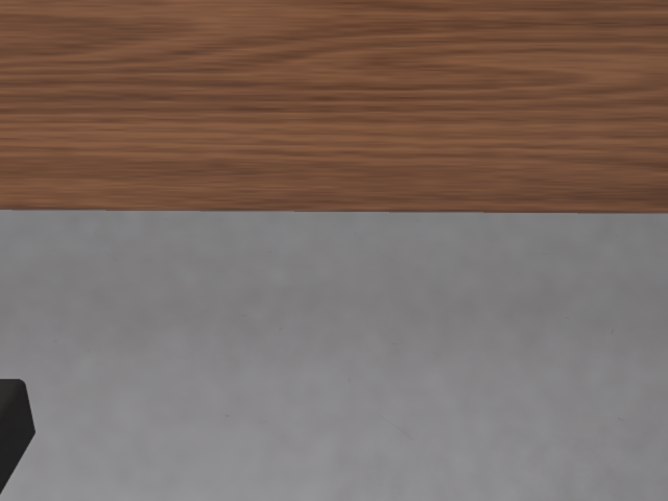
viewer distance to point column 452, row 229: 115.7cm.
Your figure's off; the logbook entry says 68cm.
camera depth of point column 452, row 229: 68cm.
